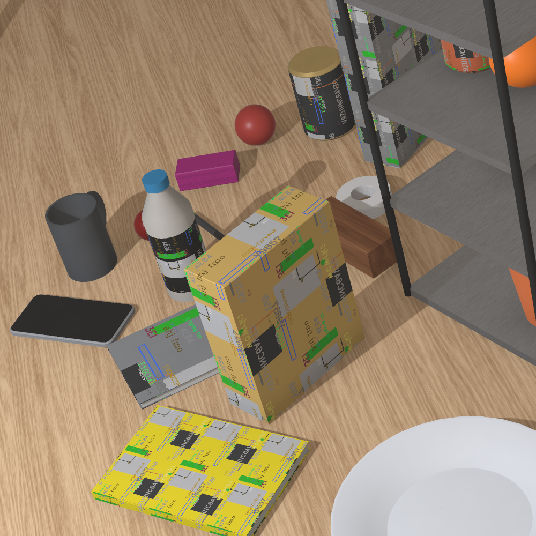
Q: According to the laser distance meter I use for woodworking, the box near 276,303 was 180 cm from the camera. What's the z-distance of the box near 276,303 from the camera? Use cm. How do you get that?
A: Depth ≈ 180.0 cm (your figure)
There's nothing to calculate: the depth is 180.0 cm.
